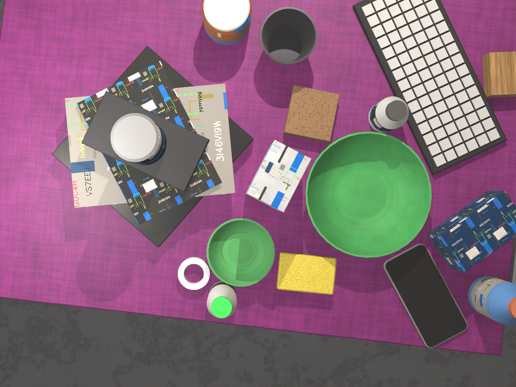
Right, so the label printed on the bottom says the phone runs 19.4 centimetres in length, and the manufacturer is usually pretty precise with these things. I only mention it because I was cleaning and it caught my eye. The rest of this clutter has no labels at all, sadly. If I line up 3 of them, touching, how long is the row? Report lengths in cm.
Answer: 58.2
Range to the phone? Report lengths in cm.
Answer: 159.3
